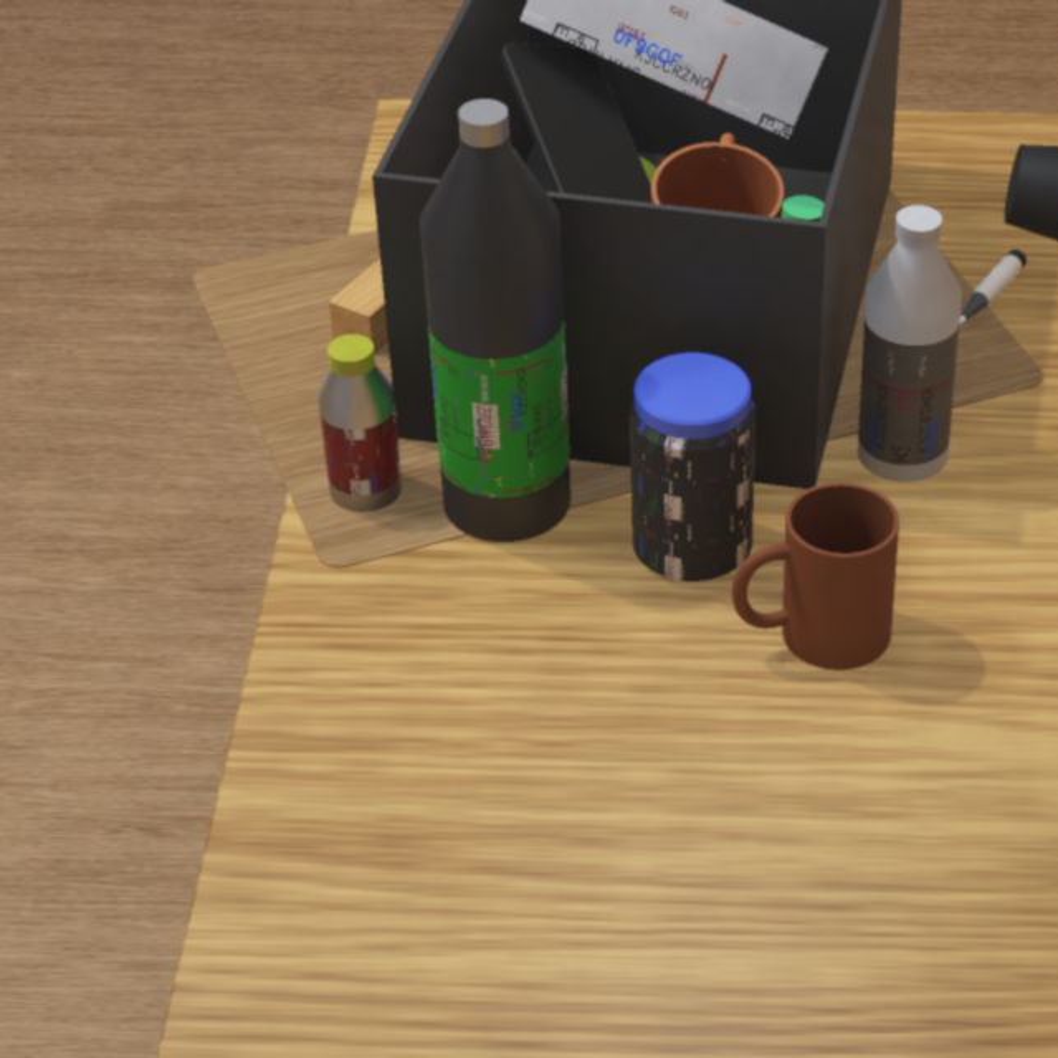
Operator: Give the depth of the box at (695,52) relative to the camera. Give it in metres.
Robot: Measured from the camera, the box at (695,52) is 1.82 m away.
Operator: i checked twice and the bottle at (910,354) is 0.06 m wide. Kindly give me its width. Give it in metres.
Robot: The span of the bottle at (910,354) from edge to edge is 0.06 m.
